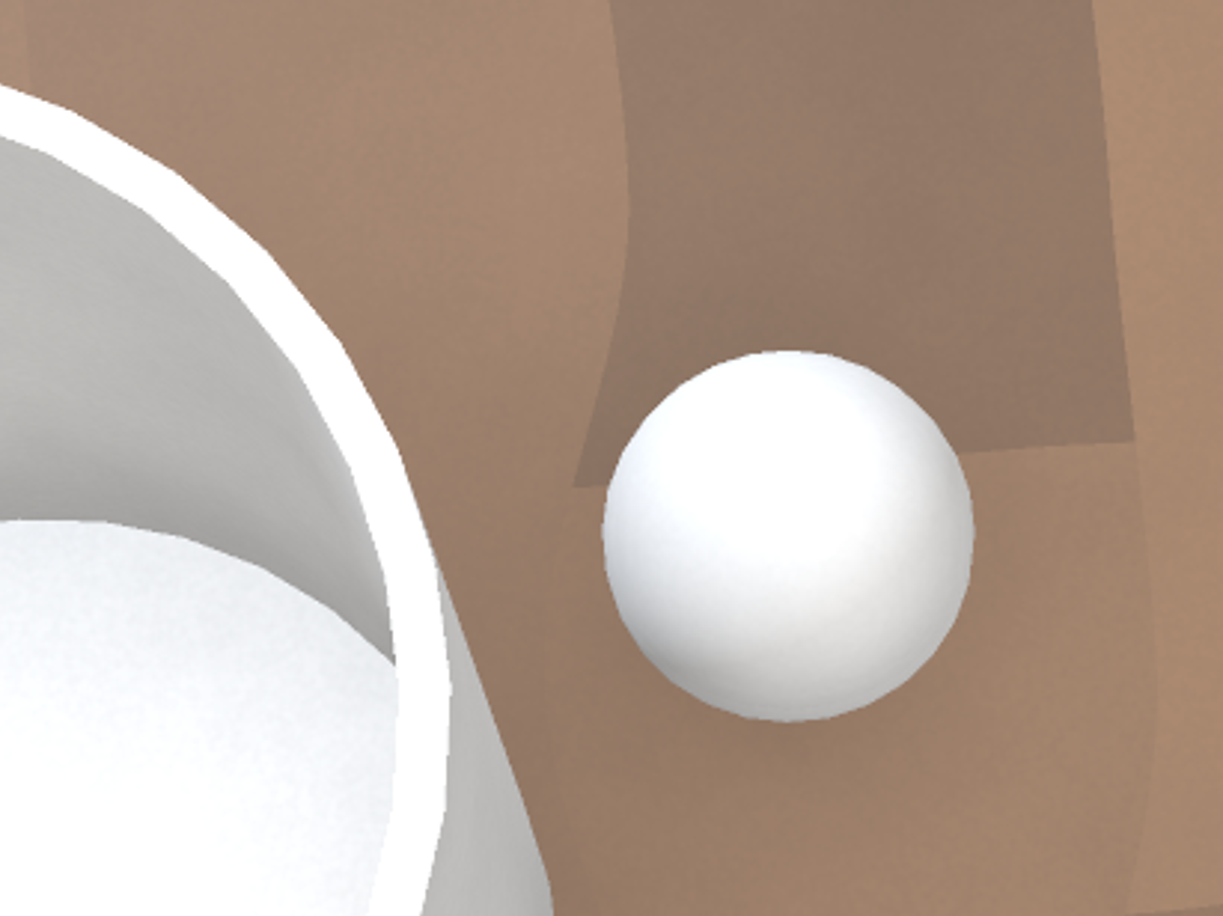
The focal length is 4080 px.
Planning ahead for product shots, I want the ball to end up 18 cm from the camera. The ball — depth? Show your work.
Physical size: about 2.9 cm
Edge pixels: (658, 406), (919, 667)
Size in the image = sqrt((919 - 658)^2 + (667 - 406)^2) = 369 px
Depth = focal length * physical size / size in the image = 4080 * 2.9 / 369 = 32.1 cm
